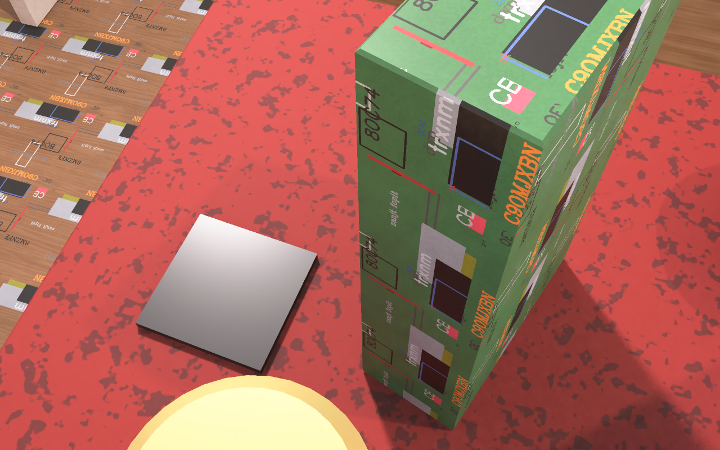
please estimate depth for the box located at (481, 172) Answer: 149 mm
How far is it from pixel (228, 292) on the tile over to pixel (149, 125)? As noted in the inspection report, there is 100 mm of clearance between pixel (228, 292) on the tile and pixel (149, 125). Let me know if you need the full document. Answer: 100 mm
